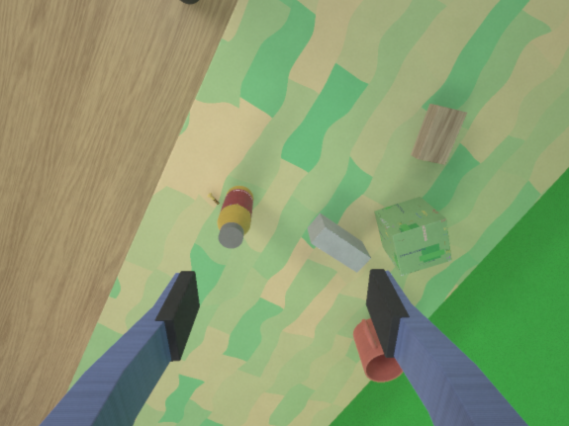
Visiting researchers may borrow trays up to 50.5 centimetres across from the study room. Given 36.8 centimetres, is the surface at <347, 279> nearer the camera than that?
no

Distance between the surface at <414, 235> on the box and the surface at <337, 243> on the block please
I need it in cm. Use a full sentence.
Measured point to point, the surface at <414, 235> on the box and the surface at <337, 243> on the block are 11 centimetres apart.

